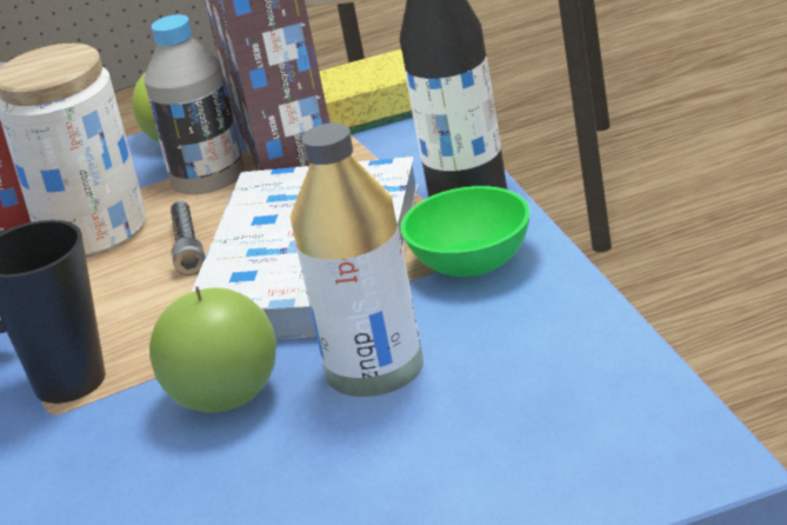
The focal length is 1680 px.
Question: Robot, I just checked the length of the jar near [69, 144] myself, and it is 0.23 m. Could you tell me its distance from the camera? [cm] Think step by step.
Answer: Actual size = 23.0 cm (your figure)
Edge pixels: (40, 49), (99, 253)
Size in the image = sqrt((99 - 40)^2 + (253 - 49)^2) = 212 px
Depth = focal length * actual size / size in the image = 1680 * 23.0 / 212 = 182.3 cm
